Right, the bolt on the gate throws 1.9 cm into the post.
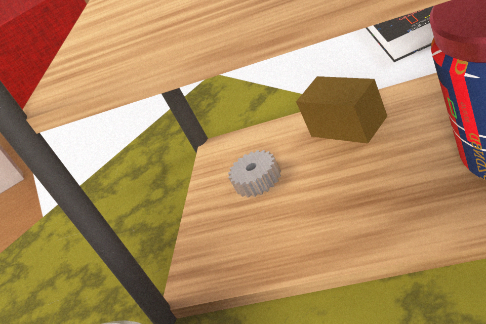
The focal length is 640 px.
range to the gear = 44.7 cm
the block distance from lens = 43.2 cm
